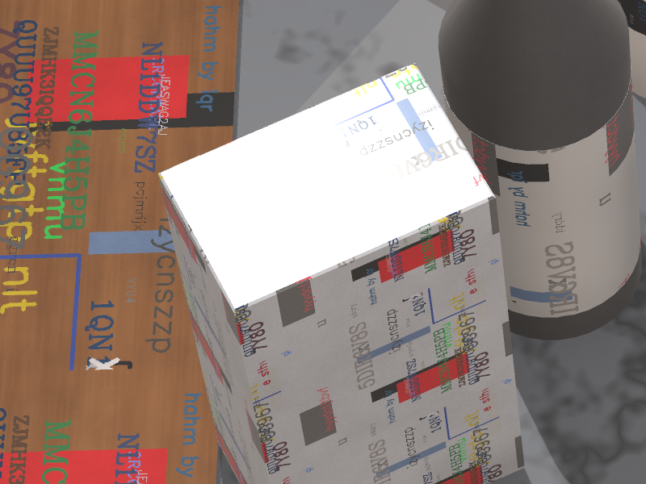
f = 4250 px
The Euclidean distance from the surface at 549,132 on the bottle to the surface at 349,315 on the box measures 0.1 metres.
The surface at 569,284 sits 1.5 metres from the camera.
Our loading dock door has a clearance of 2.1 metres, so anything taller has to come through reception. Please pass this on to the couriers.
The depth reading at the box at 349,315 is 1.3 metres.
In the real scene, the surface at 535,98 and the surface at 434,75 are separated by 0.2 metres, point to point.
